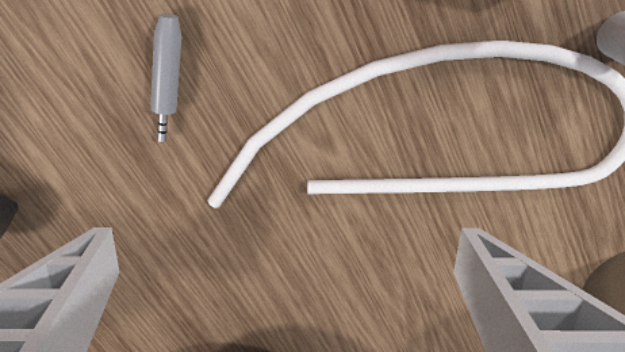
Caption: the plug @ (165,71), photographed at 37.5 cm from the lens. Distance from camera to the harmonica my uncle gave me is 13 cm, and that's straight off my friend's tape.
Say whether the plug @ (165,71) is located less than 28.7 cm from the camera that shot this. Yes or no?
no

